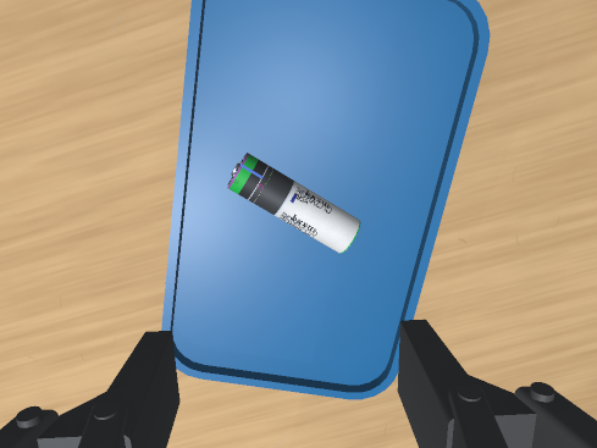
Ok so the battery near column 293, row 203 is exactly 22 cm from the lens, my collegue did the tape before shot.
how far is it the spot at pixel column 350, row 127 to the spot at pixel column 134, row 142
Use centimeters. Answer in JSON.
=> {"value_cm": 10.4}
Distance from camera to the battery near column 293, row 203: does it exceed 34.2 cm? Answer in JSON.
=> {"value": false}
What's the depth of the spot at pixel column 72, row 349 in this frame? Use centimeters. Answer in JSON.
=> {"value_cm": 26.9}
